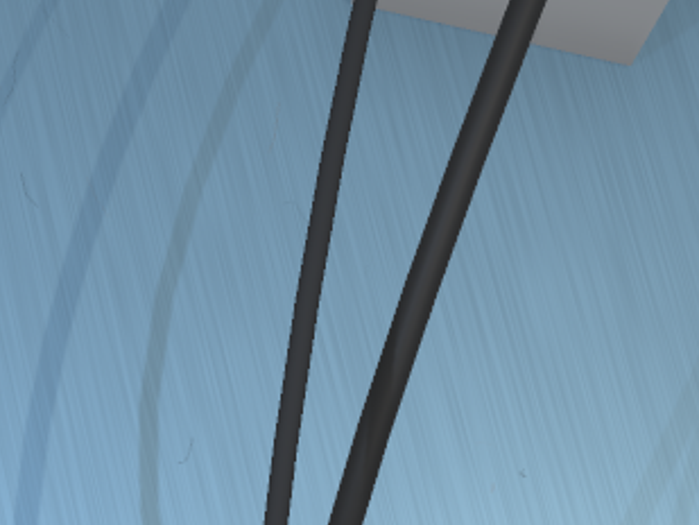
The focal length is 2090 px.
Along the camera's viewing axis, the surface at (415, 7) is 56.9 cm out.
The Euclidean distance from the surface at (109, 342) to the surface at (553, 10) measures 14.5 cm.
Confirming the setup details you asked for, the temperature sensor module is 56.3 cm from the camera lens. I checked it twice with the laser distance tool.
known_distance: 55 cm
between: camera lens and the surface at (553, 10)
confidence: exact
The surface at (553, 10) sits 55 cm from the camera.
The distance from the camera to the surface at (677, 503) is 54.9 cm.
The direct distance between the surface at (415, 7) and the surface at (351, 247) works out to 6.7 cm.
